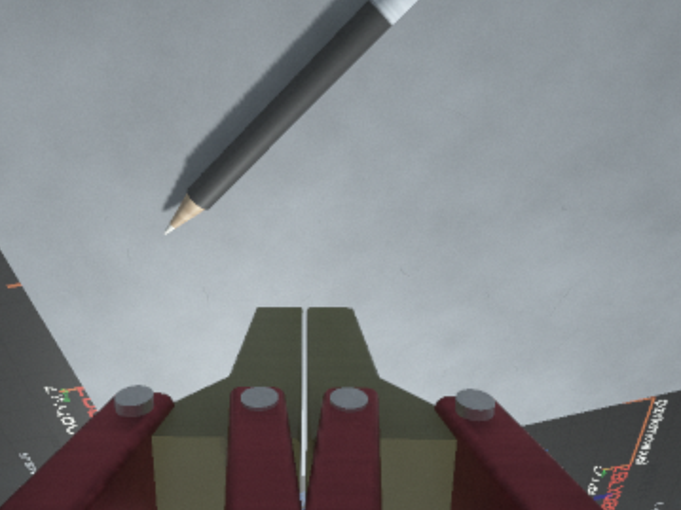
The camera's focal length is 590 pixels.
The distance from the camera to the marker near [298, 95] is 21 cm.
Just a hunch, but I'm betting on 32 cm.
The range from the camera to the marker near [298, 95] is 21 cm.
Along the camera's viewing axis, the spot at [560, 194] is 27 cm out.
